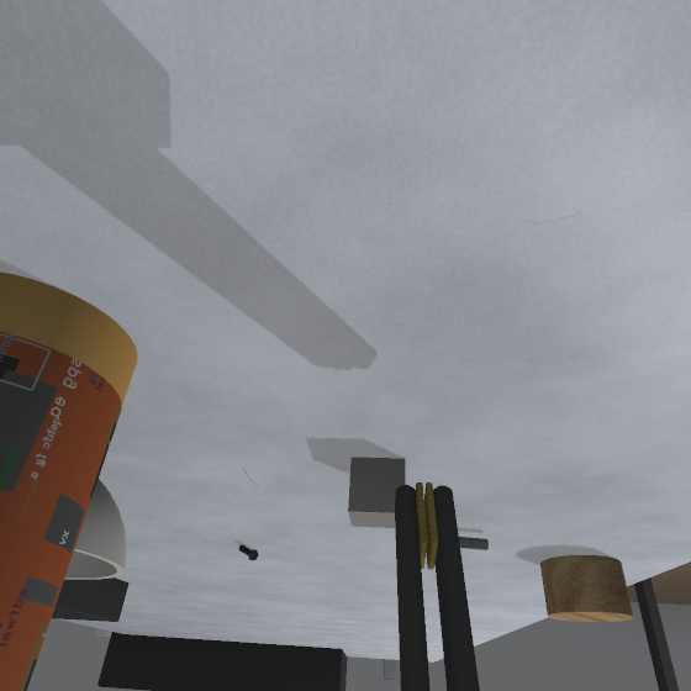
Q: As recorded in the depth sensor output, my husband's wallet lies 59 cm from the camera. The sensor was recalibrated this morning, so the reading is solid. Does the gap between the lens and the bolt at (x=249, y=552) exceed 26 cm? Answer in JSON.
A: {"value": true}
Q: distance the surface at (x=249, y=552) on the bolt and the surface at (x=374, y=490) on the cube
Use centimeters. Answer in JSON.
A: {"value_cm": 18}
